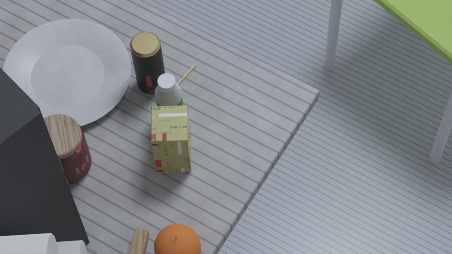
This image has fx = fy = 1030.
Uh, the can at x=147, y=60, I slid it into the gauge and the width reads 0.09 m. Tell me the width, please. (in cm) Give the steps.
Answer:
Actual size ≈ 9.0 cm (from the question)
Answer: 9.0 cm
